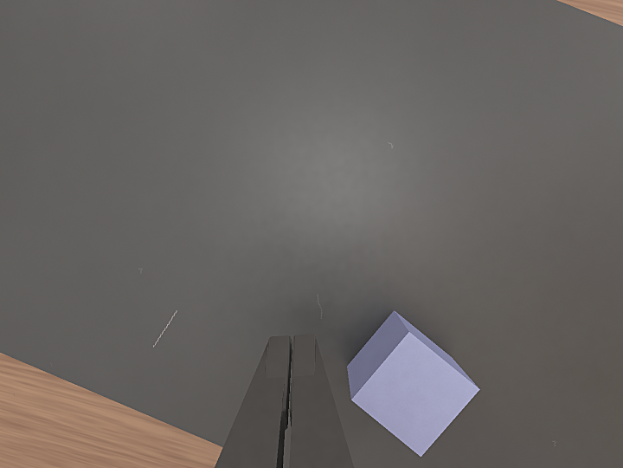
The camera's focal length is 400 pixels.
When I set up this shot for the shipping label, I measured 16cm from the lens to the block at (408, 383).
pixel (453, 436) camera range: 20cm.
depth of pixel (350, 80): 19cm.
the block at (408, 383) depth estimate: 16cm.
